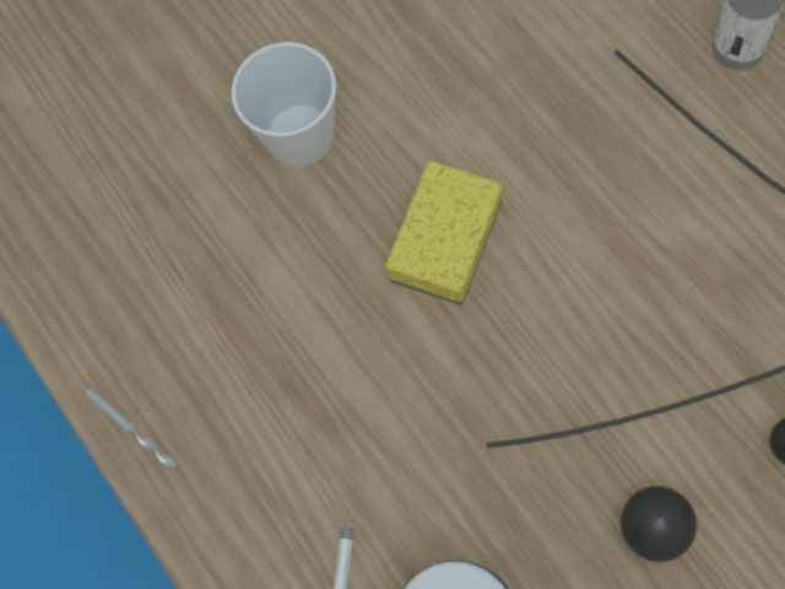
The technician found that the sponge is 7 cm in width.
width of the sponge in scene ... 7 cm
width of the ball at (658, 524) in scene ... 6 cm
